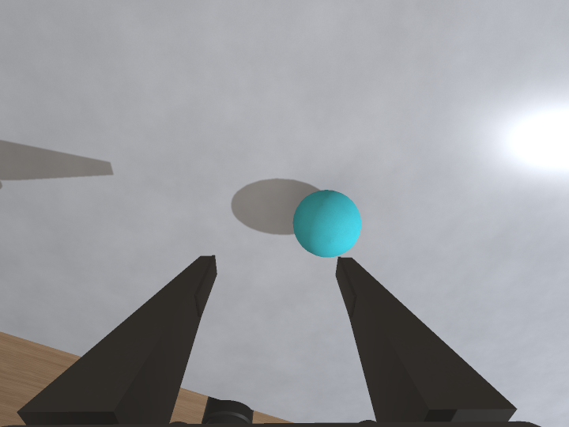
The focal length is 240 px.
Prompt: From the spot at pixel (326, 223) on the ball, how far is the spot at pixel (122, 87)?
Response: 0.225 m.

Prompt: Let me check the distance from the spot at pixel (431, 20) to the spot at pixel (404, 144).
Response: 0.101 m.

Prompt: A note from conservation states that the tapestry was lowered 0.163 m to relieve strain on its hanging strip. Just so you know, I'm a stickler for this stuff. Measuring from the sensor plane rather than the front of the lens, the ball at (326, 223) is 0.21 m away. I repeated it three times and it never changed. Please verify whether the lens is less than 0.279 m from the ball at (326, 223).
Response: Yep.

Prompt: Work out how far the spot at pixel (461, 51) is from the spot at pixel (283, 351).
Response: 0.424 m.

